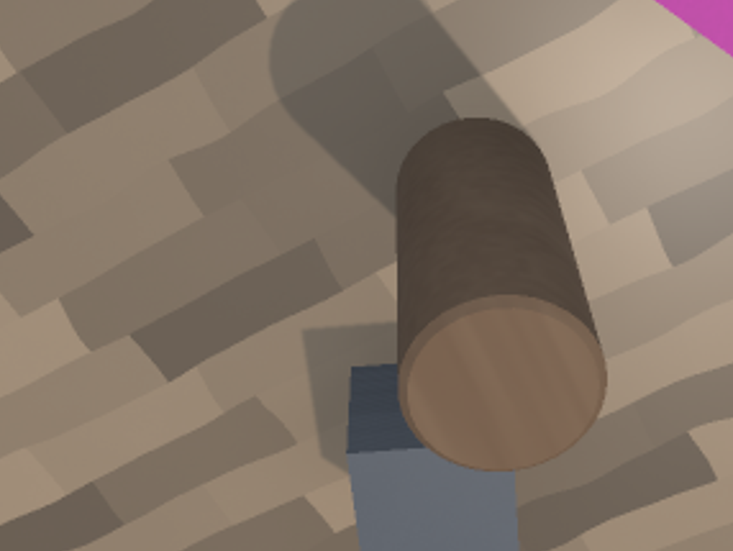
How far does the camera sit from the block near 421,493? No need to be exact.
roughly 0.23 m
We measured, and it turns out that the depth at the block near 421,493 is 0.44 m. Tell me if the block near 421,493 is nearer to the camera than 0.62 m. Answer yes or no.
yes
